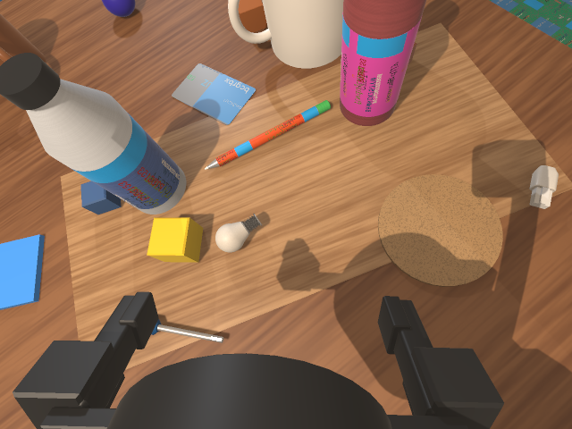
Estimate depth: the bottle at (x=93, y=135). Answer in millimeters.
206 millimetres
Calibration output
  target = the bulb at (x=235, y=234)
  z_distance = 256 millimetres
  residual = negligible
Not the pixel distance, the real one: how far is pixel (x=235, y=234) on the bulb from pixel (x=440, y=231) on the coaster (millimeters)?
166 millimetres
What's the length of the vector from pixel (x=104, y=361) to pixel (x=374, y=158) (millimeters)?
252 millimetres
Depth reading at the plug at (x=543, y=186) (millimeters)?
246 millimetres
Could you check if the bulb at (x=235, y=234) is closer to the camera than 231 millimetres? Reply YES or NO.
NO
